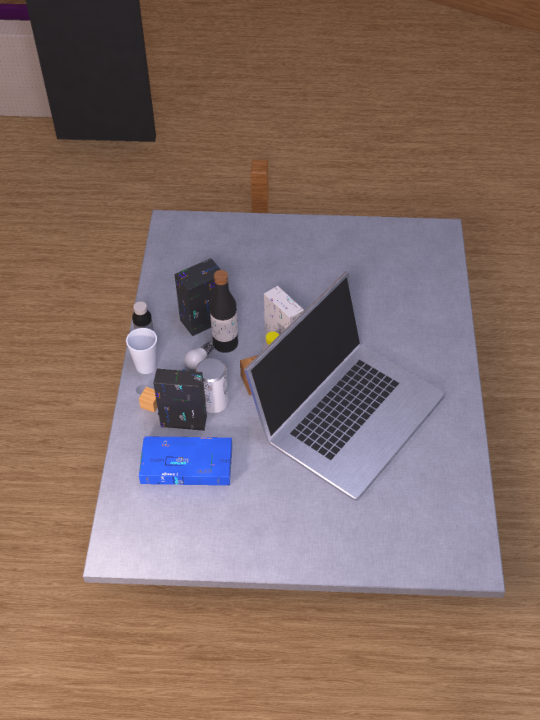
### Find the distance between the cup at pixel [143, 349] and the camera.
The camera depth at the cup at pixel [143, 349] is 2.18 m.

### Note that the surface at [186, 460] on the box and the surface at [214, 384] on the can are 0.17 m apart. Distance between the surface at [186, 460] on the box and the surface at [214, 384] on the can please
A string stretched from the surface at [186, 460] on the box to the surface at [214, 384] on the can would measure 0.17 m.

